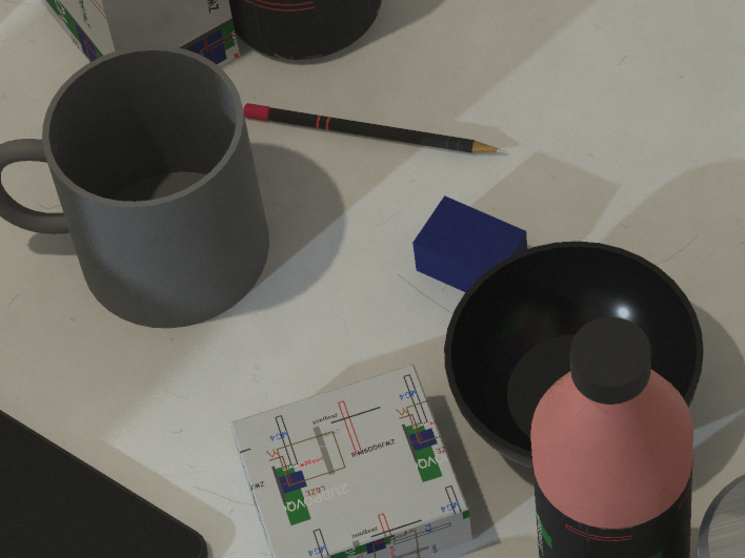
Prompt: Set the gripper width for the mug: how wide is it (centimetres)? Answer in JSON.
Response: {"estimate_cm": 13}

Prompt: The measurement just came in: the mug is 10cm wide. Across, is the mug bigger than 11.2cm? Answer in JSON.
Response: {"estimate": false}

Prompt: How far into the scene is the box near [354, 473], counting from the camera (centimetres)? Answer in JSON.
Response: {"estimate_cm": 86.8}

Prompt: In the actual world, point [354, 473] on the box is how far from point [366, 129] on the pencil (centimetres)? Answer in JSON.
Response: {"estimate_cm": 15.6}

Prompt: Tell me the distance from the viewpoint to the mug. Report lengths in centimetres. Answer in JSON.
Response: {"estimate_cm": 95.4}

